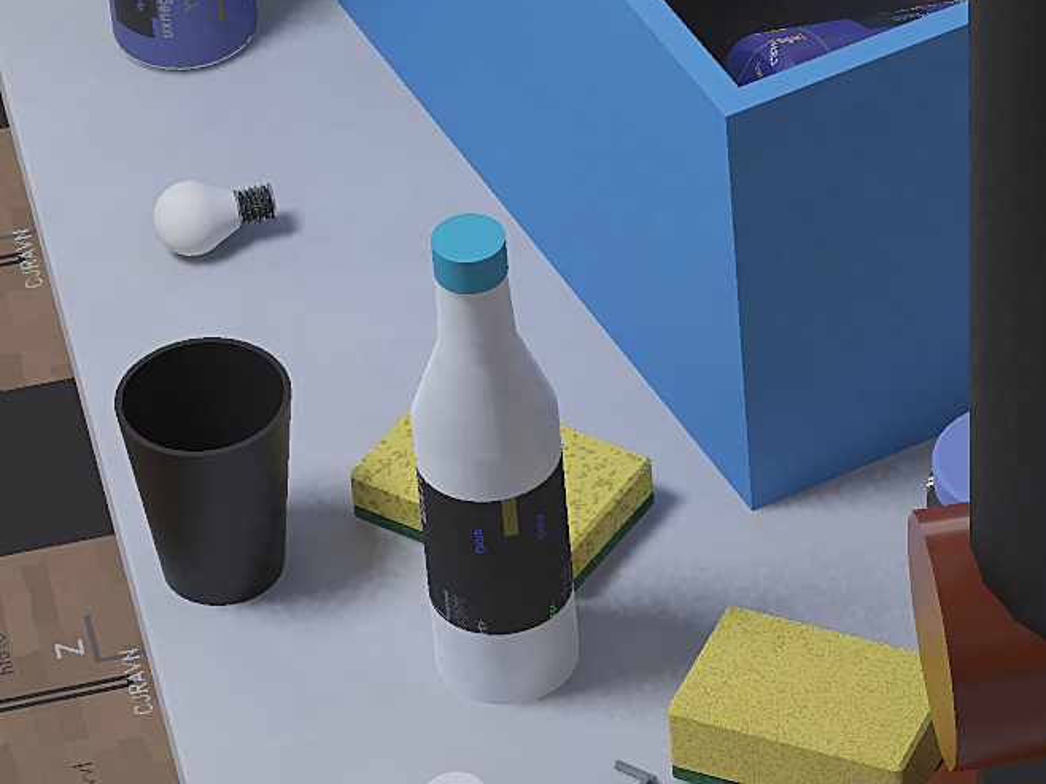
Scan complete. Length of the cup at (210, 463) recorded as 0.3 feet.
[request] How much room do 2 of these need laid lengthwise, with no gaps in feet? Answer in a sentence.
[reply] That would be 0.6 feet.
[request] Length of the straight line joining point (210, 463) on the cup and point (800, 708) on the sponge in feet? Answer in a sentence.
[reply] The segment joining point (210, 463) on the cup and point (800, 708) on the sponge has a length of 0.7 feet.
